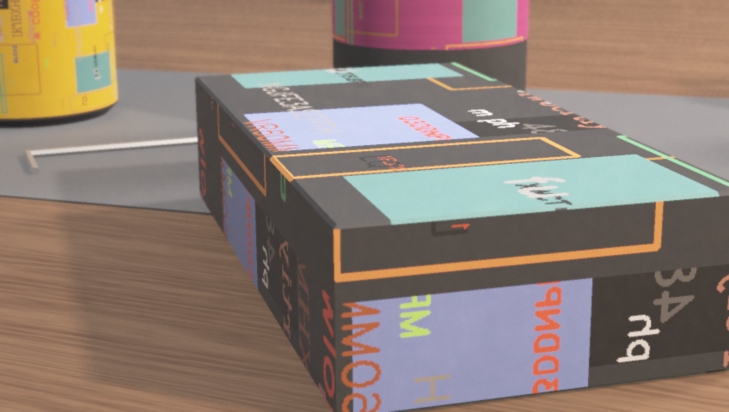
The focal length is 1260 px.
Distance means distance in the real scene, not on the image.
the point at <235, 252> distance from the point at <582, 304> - 12 cm
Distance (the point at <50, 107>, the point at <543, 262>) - 32 cm
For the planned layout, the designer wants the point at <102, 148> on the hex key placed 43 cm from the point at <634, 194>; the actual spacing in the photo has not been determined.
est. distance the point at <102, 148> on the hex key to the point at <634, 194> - 27 cm
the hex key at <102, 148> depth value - 48 cm
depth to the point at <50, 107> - 52 cm
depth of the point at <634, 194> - 26 cm
